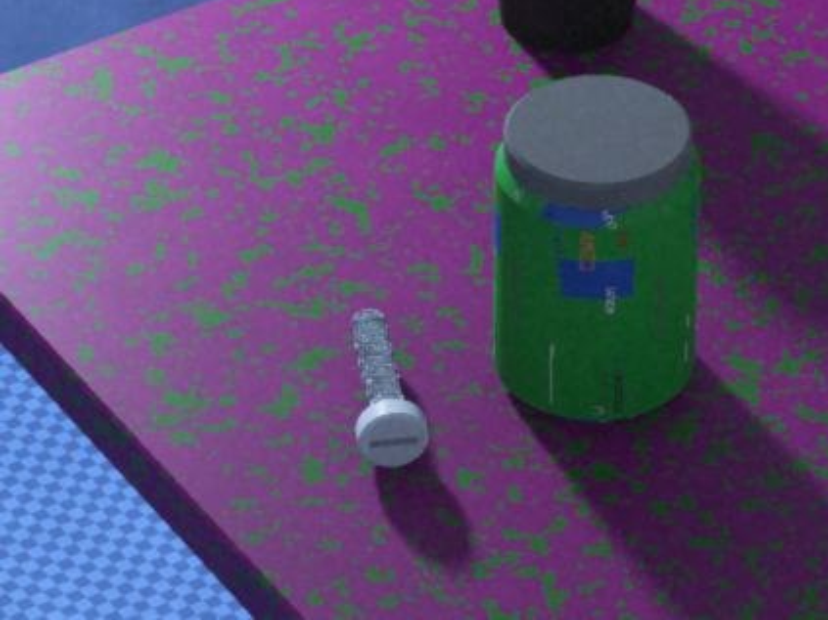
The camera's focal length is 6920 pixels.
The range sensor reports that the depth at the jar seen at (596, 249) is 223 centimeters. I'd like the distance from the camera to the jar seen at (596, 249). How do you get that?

Depth = 223.0 cm (as stated)
Answer: 223.0 cm
